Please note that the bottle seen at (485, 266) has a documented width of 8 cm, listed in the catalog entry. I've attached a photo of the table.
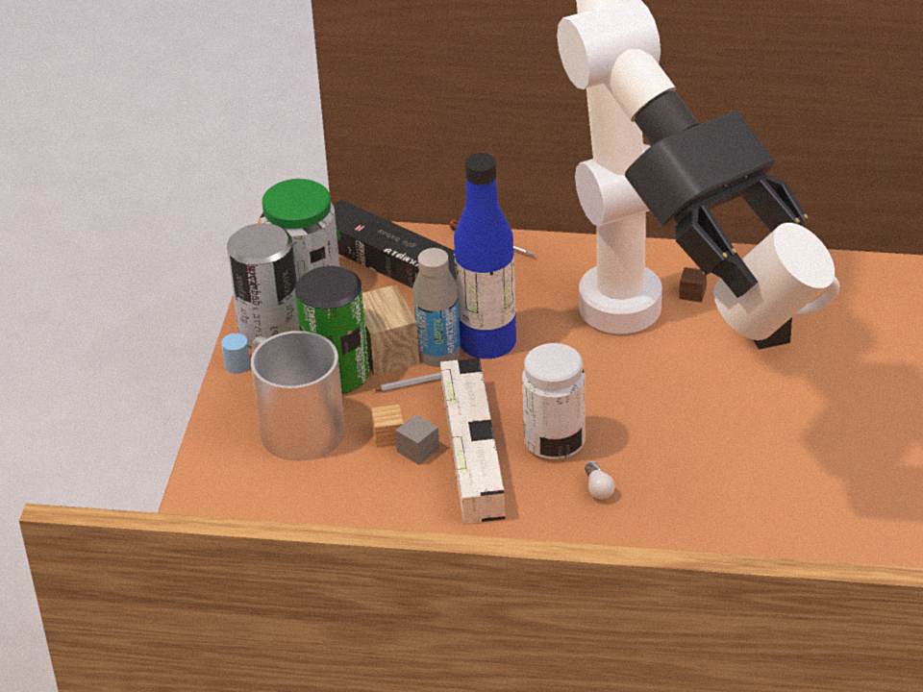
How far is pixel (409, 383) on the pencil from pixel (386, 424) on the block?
12 cm
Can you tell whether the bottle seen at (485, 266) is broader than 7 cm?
Yes
